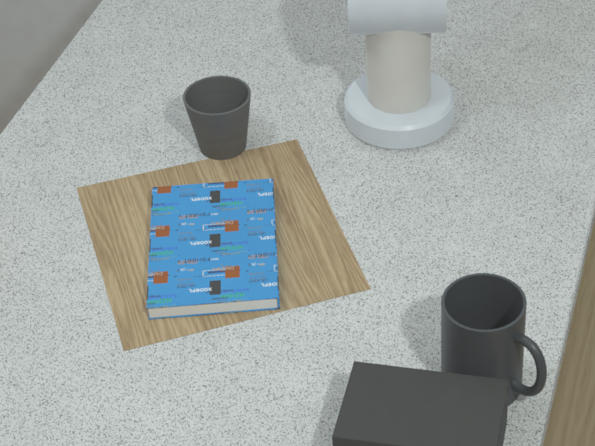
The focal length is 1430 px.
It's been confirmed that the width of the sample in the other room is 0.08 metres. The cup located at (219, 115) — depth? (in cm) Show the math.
Real size ≈ 7.1 cm
Endpoints: (188, 115), (248, 120)
Apparent size = √((248 - 188)² + (120 - 115)²) = 60 px
Distance = focal length · real size / apparent size = 1430 · 7.1 / 60 = 169.2 cm
